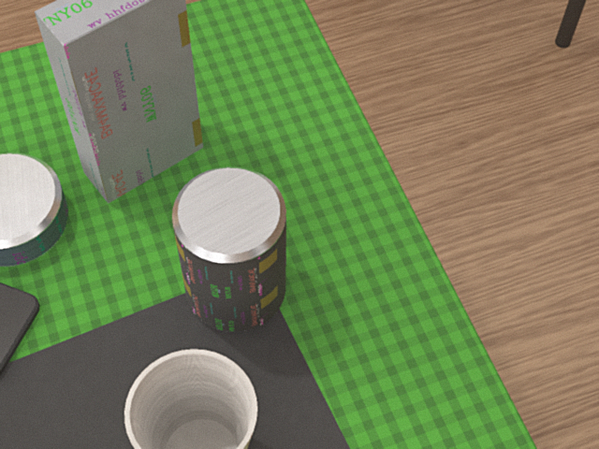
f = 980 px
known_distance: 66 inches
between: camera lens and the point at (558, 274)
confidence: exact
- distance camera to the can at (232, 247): 27.1 inches
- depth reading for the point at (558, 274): 66 inches
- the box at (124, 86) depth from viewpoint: 29.6 inches
